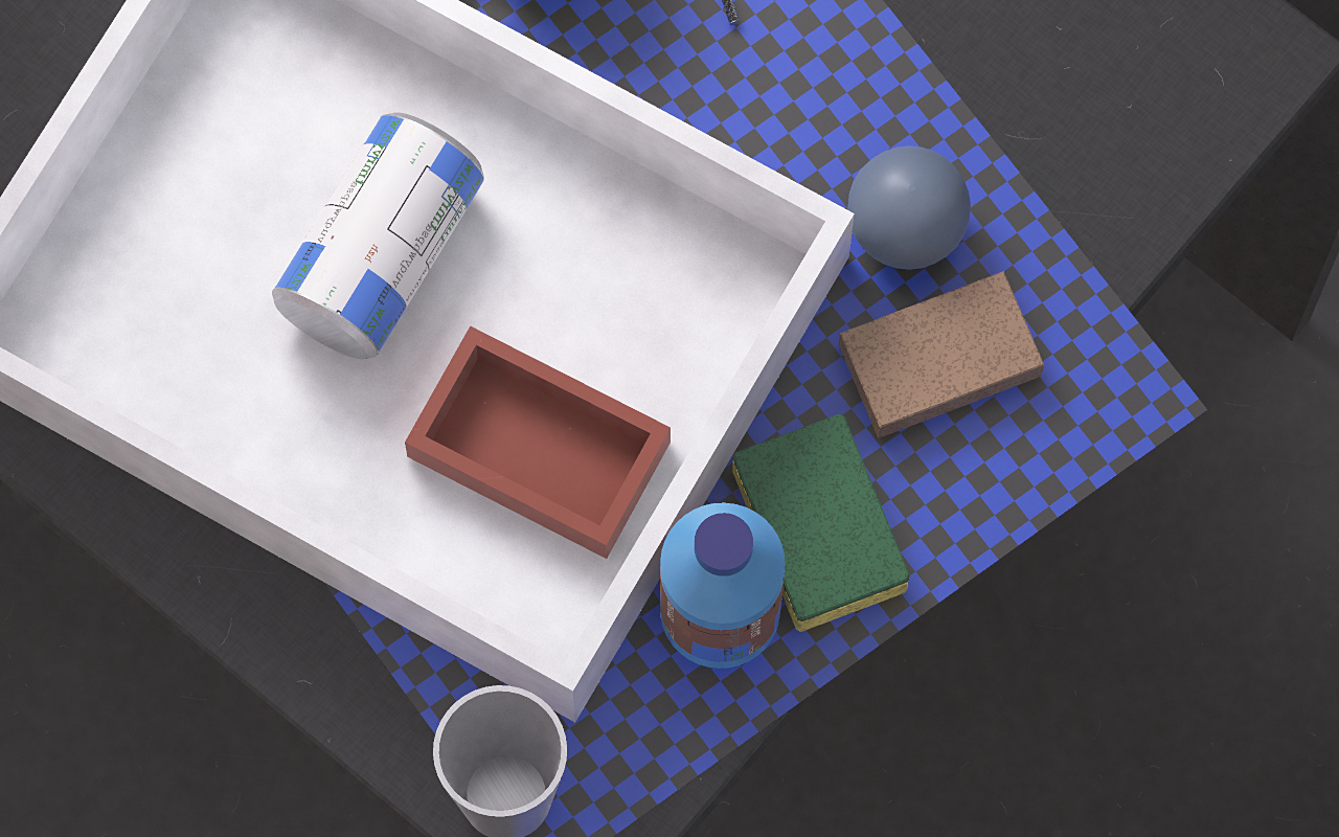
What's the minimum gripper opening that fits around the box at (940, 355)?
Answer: 0.06 metres
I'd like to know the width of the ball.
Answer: 0.07 metres
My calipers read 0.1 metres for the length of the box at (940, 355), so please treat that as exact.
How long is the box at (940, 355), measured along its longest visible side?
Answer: 0.1 metres
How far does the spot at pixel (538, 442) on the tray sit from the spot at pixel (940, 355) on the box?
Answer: 0.23 metres
